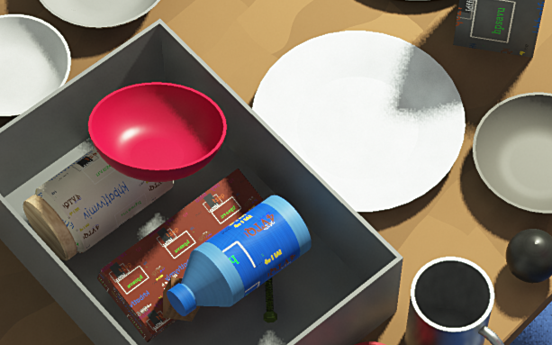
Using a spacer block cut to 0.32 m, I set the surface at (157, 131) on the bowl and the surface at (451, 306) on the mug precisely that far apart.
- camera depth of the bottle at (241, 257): 1.57 m.
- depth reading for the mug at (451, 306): 1.66 m.
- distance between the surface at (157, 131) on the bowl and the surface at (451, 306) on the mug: 0.32 m.
